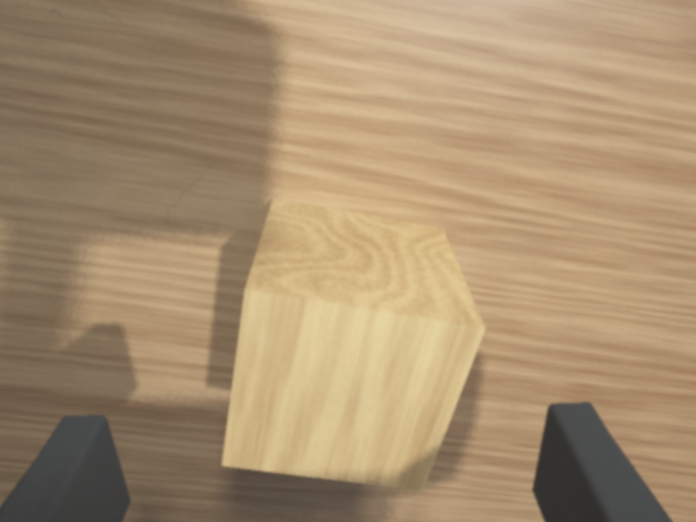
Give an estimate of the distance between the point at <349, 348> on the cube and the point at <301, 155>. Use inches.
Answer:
They're about 1.9 inches apart.
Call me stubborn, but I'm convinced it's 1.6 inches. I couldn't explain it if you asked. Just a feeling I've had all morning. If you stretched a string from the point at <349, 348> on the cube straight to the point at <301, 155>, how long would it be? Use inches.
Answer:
They're about 1.9 inches apart.
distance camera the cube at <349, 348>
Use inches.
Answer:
Estimated at 3.6 inches.
